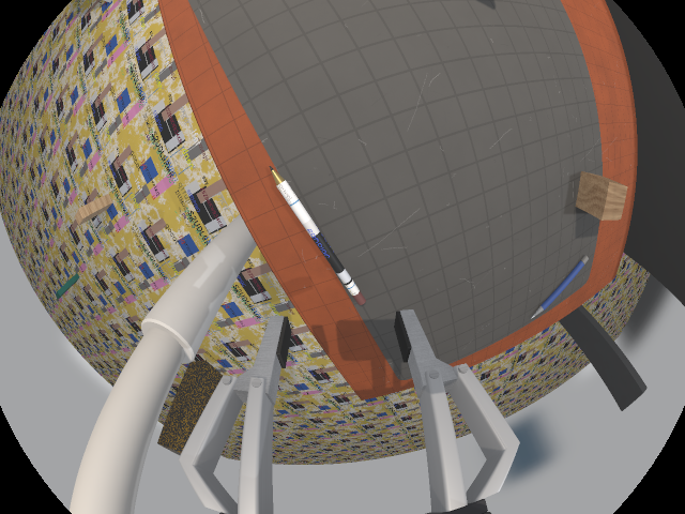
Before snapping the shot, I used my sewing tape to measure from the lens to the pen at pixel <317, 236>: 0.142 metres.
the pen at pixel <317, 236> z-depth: 0.142 metres
